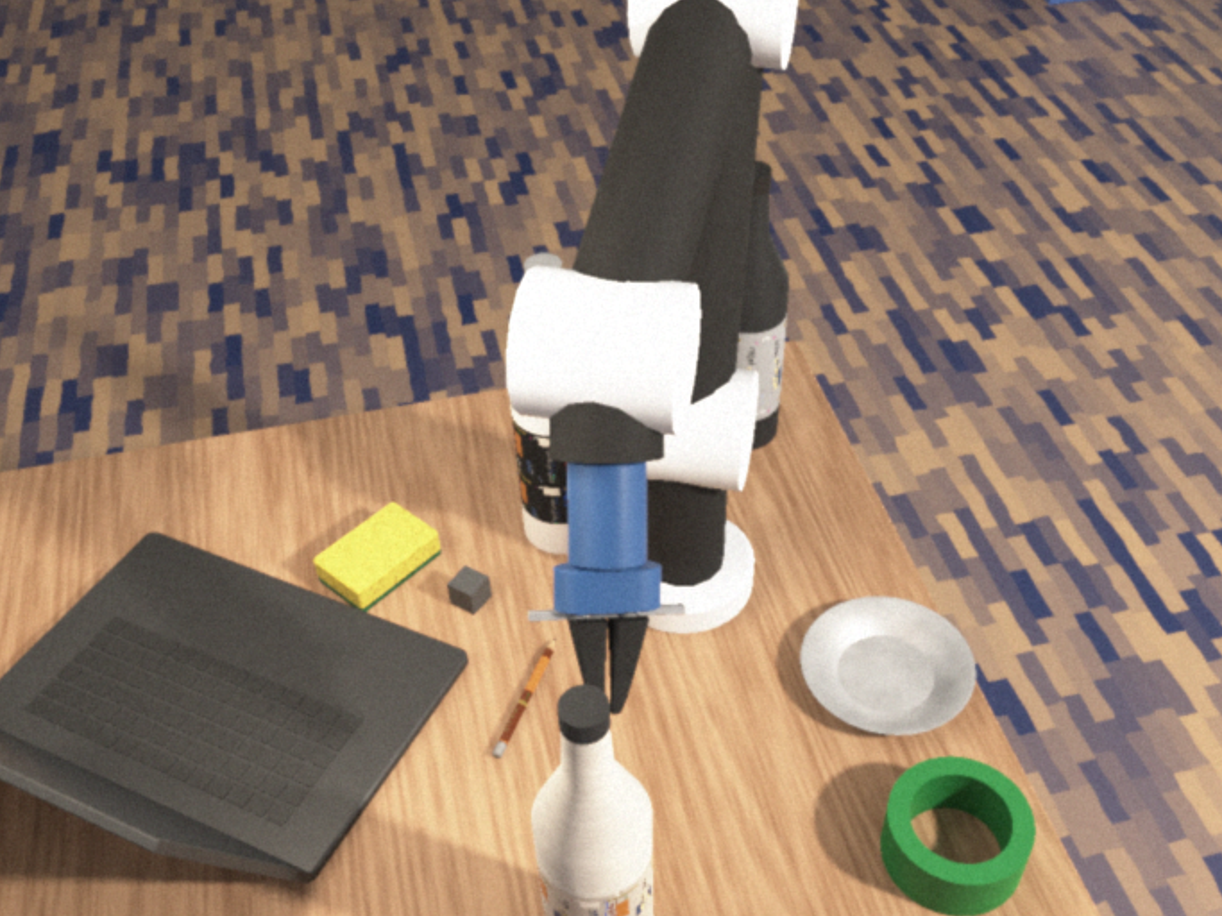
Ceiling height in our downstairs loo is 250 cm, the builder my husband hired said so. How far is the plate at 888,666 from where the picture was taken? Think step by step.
Real size ≈ 14.6 cm
Edge pixels: (802, 665), (974, 665)
Size in pixels = 974 - 802 = 172 px
Focal length ≈ 1310 px
Distance from the camera = focal length × real size / size in pixels = 1310 × 14.6 / 172 = 111.2 cm
